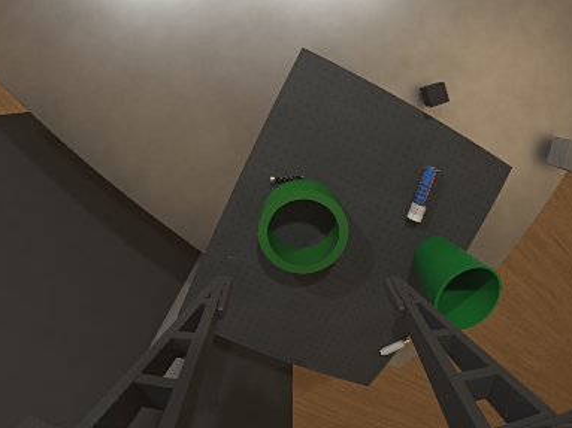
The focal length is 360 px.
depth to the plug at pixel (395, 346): 473 millimetres
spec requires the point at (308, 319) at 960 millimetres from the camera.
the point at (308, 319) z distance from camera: 469 millimetres
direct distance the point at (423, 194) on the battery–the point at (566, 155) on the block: 209 millimetres
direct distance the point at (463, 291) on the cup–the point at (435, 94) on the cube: 234 millimetres
